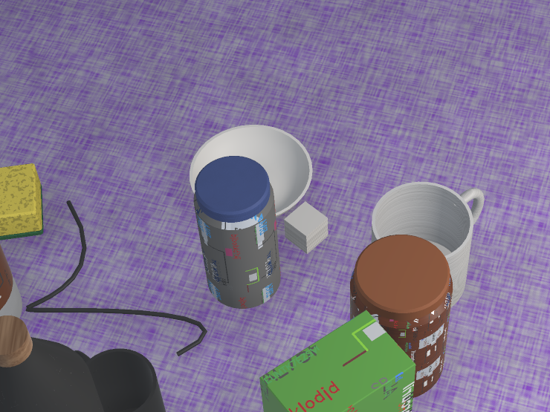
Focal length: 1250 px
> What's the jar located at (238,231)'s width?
0.067 m
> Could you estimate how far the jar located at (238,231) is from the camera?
1.074 m
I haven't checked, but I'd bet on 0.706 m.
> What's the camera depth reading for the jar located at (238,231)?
1.074 m
